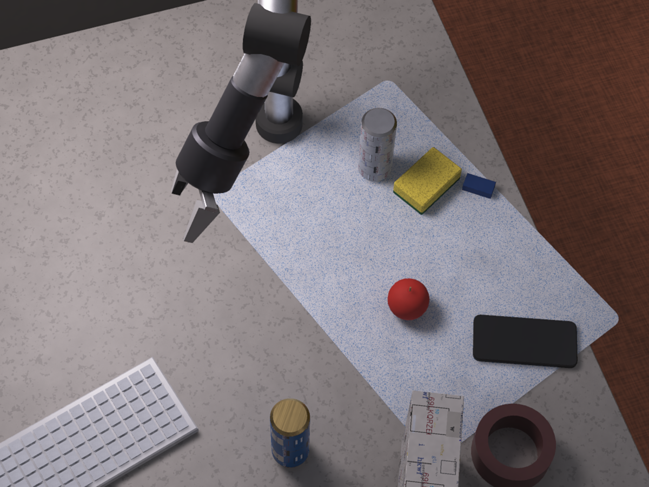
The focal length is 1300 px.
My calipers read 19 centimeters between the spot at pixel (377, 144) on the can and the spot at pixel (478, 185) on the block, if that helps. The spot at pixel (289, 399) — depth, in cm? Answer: 172 centimeters
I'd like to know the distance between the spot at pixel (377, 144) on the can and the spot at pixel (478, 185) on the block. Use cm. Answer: 19 centimeters
